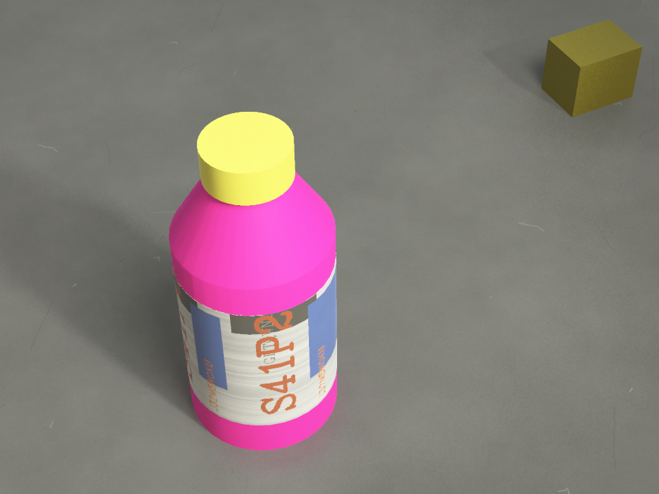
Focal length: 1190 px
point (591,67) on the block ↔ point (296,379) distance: 233mm
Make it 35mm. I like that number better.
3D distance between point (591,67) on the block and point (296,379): 233mm
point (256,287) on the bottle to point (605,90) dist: 263mm
